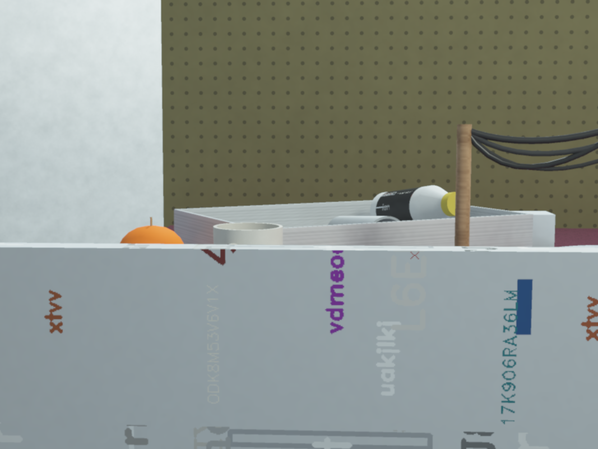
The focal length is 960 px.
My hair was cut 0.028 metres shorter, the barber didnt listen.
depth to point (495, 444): 0.561 metres.
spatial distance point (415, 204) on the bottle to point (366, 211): 0.174 metres.
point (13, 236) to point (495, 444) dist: 2.931 metres.
